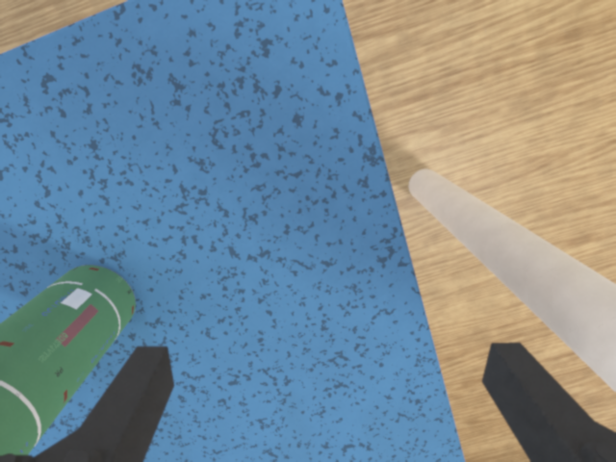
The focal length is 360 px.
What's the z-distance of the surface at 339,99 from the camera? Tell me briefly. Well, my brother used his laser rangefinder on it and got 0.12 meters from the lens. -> The camera is 0.12 meters from the surface at 339,99.
